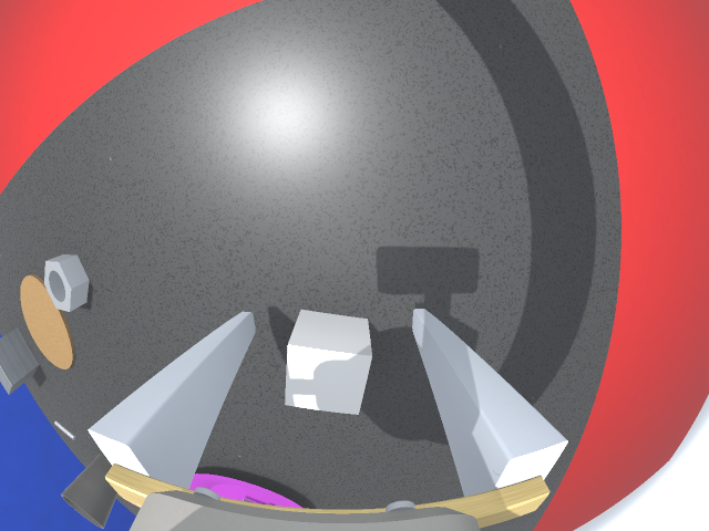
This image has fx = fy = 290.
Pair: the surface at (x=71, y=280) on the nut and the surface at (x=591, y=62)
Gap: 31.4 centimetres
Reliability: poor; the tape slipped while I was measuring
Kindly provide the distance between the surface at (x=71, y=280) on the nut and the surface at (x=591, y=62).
39.4 centimetres
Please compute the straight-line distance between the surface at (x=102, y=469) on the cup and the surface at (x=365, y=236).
42.3 centimetres
